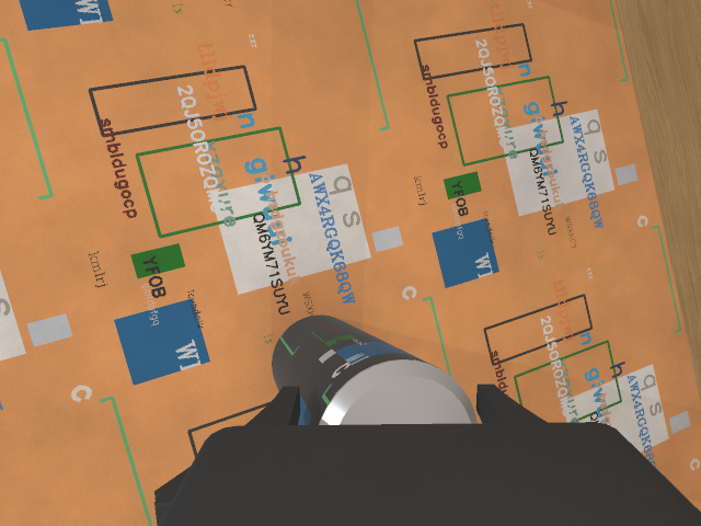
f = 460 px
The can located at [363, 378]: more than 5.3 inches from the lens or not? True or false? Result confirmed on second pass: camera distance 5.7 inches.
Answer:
true
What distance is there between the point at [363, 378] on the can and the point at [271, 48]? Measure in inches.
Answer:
8.8 inches
